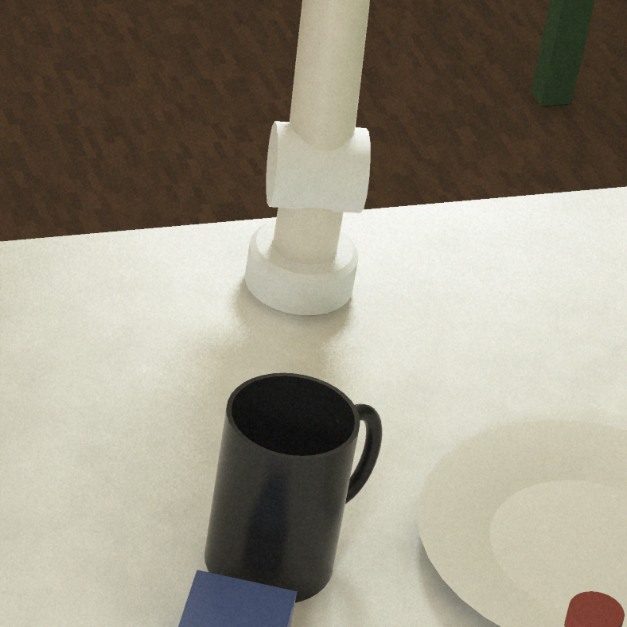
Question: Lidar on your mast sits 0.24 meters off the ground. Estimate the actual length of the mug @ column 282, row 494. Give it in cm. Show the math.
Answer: Depth ≈ 164.3 cm
Edges: (249, 580), (320, 380)
Apparent span = √((320 − 249)² + (580 − 380)²) = 212 px
Focal length ≈ 2790 px
Actual span = depth × apparent span / focal length = 164.3 × 212 / 2790 = 12.5 cm
